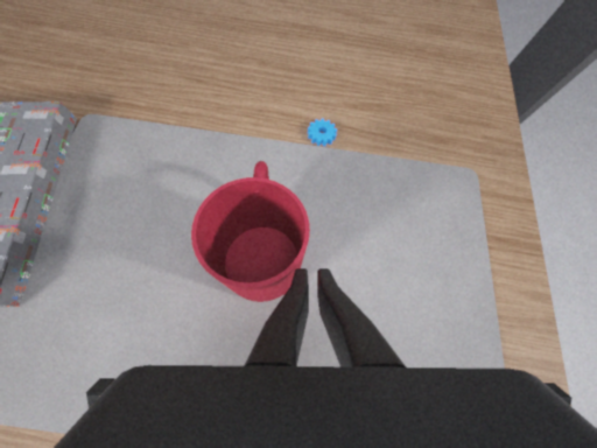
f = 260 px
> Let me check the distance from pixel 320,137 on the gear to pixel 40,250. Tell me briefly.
About 31.9 cm apart.
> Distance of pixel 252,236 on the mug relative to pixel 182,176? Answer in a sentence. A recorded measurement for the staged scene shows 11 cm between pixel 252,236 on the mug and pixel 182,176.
It comes to 11 cm.
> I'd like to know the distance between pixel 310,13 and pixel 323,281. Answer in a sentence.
I get 46.4 cm.
